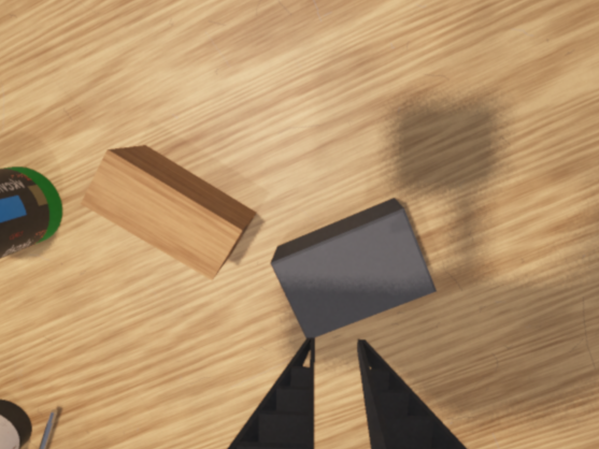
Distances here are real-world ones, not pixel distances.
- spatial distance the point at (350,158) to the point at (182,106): 4.4 inches
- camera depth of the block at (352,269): 10.2 inches
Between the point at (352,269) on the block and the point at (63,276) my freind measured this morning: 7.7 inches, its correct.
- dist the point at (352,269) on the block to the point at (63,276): 7.7 inches
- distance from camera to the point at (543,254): 10.9 inches
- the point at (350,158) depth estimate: 10.6 inches
